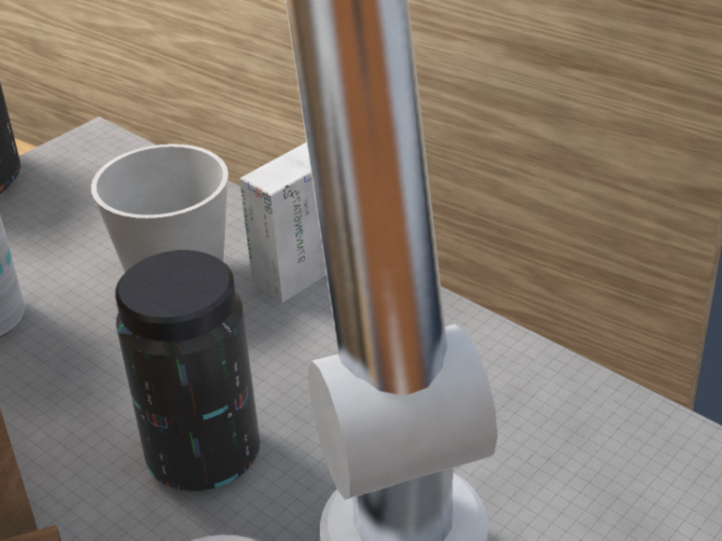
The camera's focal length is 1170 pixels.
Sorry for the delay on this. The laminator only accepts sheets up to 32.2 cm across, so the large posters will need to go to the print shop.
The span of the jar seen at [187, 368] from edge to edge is 6 cm.
